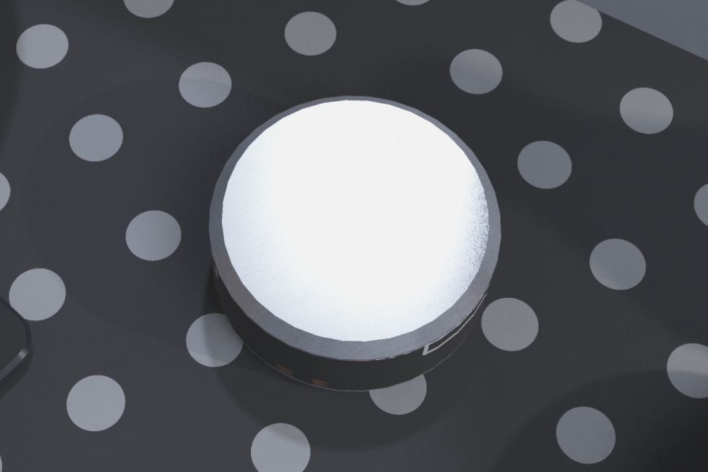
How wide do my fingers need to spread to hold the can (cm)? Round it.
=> 8
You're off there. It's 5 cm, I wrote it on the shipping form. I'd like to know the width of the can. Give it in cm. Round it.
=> 5
